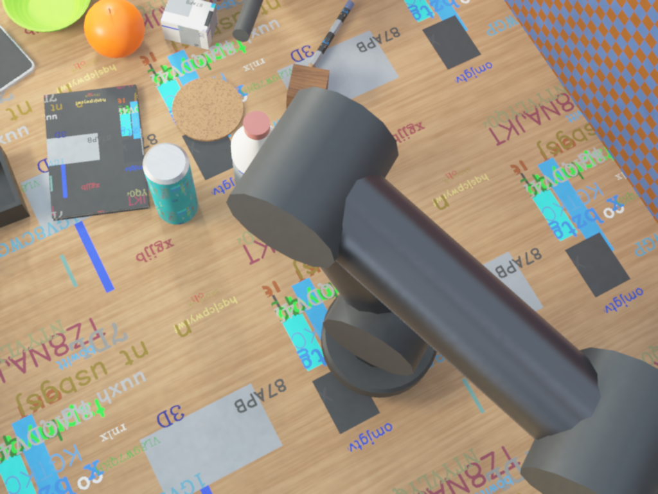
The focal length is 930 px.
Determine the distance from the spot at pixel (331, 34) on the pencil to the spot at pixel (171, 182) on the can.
36 centimetres
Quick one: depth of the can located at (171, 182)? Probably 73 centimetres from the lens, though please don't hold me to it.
105.7 centimetres
